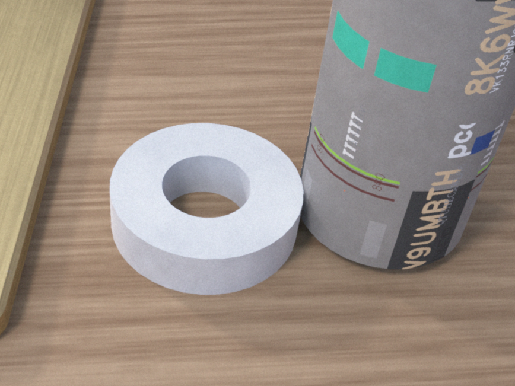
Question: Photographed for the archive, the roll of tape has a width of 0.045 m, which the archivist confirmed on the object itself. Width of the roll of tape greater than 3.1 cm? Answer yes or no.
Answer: Yes

